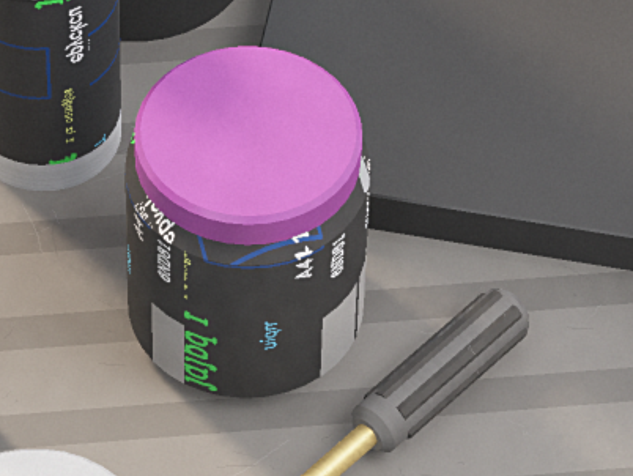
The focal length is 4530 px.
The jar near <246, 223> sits 148 centimeters from the camera.
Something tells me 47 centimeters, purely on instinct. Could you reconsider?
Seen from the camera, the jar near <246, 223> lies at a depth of 148 centimeters.
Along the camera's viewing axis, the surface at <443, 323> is 159 centimeters out.
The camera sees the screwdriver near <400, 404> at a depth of 154 centimeters.
